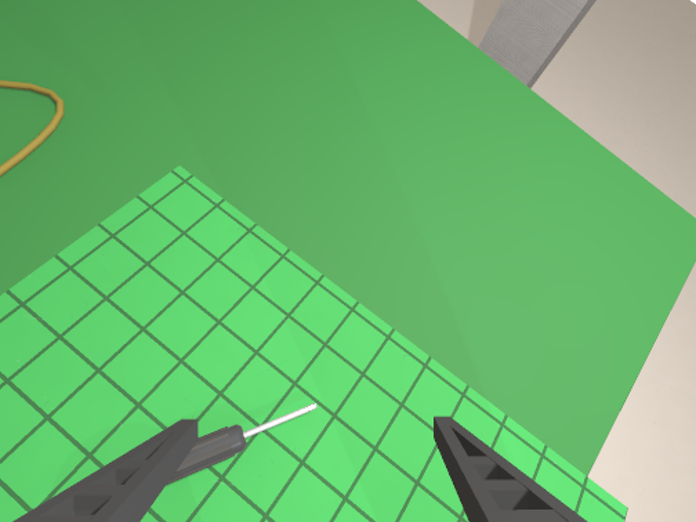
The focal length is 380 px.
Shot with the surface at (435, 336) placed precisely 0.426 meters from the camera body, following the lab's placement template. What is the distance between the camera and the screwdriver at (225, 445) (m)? 0.321
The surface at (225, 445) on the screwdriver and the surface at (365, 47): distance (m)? 0.601
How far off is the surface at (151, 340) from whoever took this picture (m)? 0.367
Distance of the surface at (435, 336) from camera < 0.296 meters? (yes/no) No.
